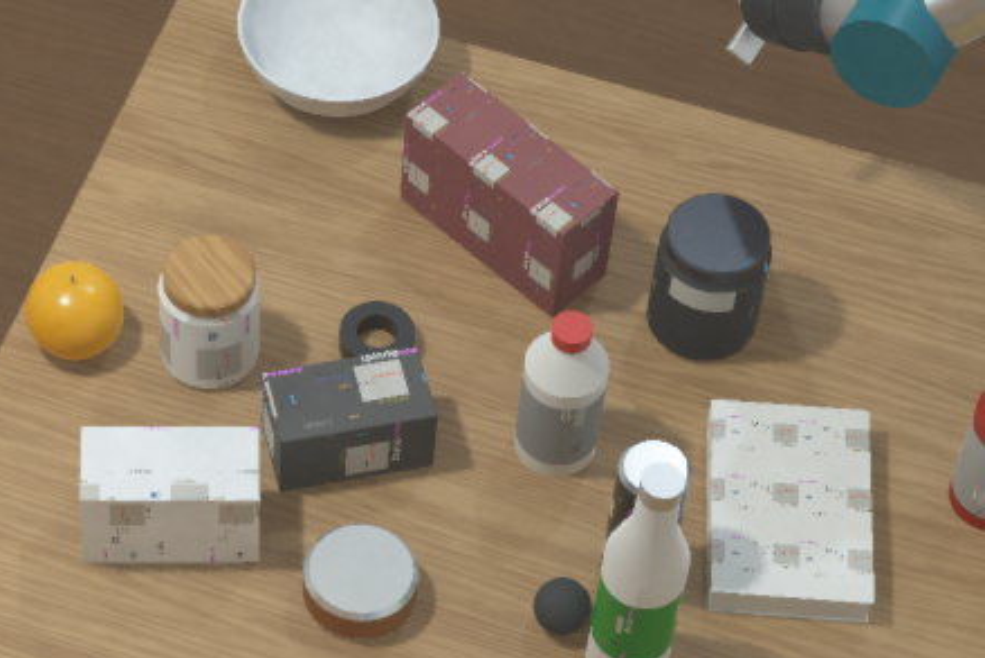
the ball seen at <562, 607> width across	0.04 metres.
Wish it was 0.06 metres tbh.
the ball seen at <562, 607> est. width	0.04 metres.
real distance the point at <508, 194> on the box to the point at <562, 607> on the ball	0.34 metres.
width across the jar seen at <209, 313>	0.07 metres.
